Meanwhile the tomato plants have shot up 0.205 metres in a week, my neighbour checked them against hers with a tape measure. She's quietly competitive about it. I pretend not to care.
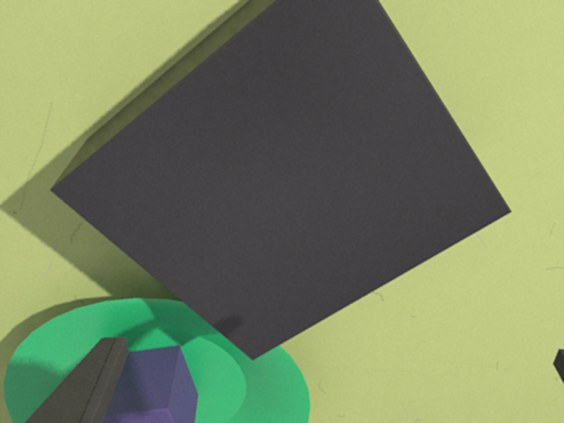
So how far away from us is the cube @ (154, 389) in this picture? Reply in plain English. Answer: The cube @ (154, 389) is at a depth of 0.231 metres.
